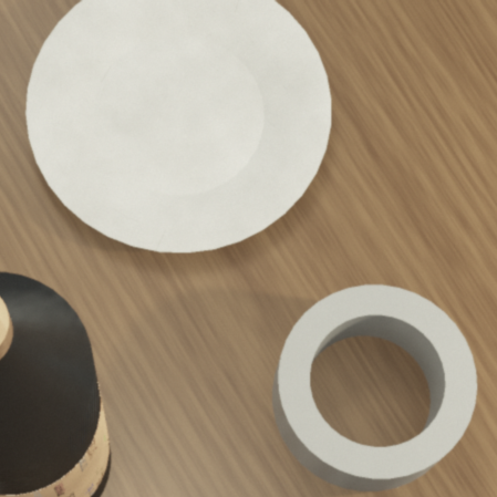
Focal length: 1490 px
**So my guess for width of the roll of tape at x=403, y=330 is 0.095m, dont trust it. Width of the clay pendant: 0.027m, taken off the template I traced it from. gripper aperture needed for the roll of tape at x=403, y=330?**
0.117m.

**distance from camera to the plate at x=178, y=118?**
0.92m.

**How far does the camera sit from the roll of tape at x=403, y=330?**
0.858m.

